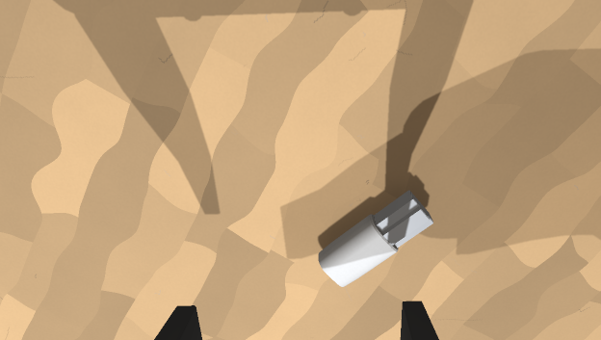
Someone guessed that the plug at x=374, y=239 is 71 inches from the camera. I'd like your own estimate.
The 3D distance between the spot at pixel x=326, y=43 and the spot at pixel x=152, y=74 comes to 2 inches.
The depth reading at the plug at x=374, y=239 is 5 inches.
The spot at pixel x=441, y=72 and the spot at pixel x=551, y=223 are 3 inches apart.
